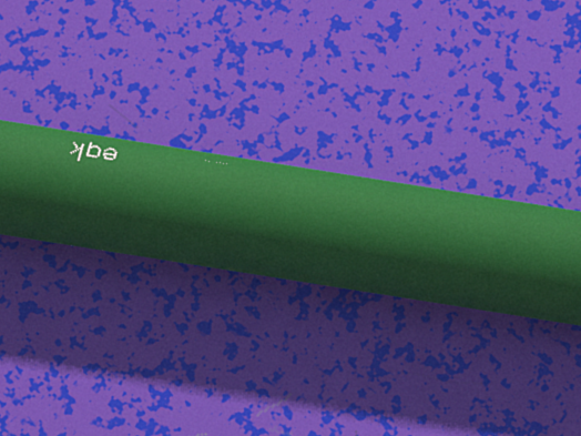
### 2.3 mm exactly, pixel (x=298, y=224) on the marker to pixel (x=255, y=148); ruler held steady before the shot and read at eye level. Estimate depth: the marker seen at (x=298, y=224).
Estimated at 32.7 cm.

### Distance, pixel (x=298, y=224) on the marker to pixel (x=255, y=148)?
I think there's been a mix-up: it looks like 2.3 cm, not 2.3 mm.

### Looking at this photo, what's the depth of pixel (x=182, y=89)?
Approximately 34.9 cm.

